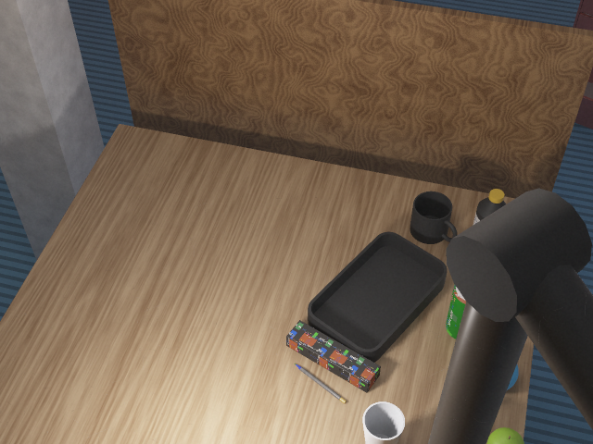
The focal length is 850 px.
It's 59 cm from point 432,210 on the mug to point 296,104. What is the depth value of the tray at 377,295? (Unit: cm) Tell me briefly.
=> 247 cm from the camera.
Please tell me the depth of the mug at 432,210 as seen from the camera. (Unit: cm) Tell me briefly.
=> The camera is 265 cm from the mug at 432,210.
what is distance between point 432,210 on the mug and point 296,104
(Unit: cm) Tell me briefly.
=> 59 cm
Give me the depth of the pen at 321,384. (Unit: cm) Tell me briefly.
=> The depth is 228 cm.
